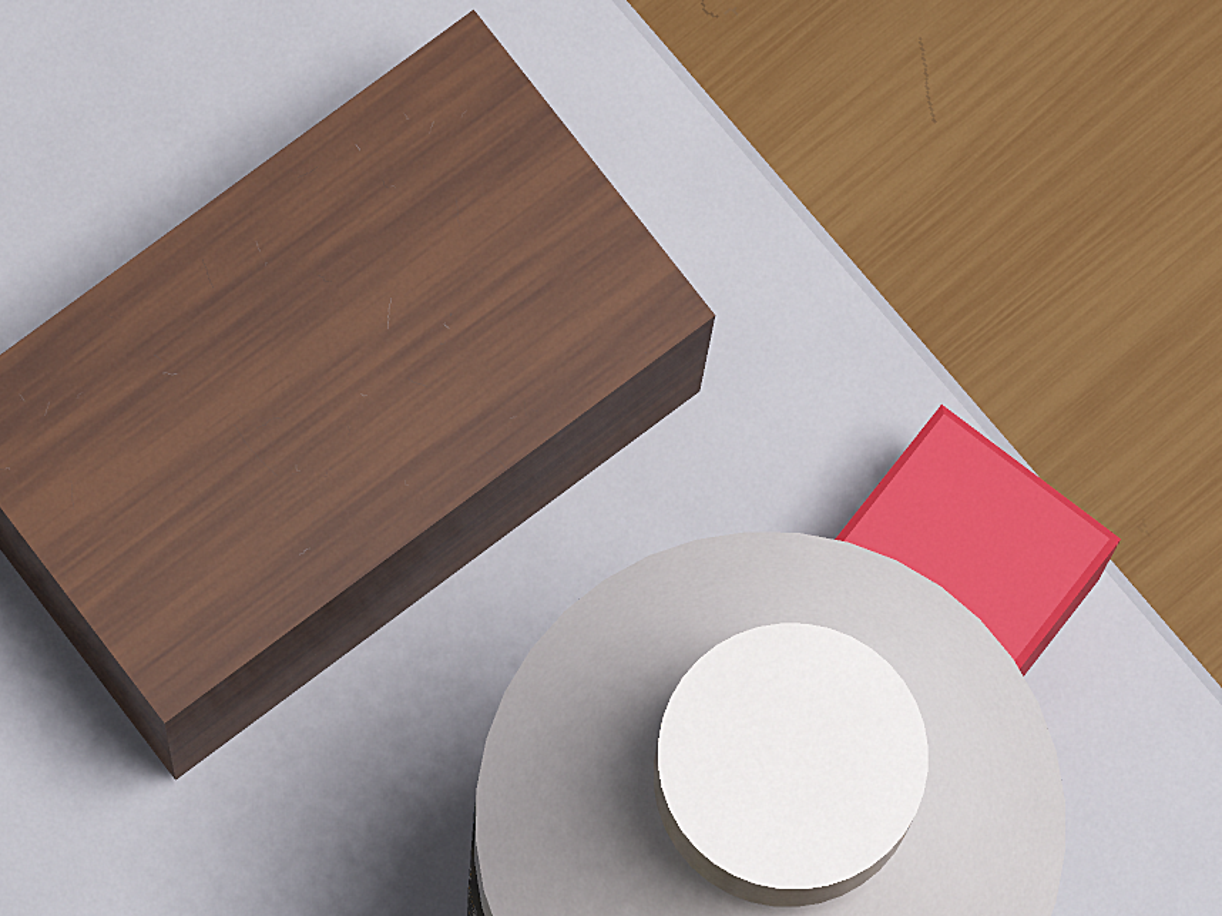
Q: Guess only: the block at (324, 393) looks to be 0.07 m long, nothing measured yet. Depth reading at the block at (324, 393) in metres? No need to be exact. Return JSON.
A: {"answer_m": 0.82}
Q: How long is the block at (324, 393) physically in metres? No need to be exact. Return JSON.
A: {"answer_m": 0.09}
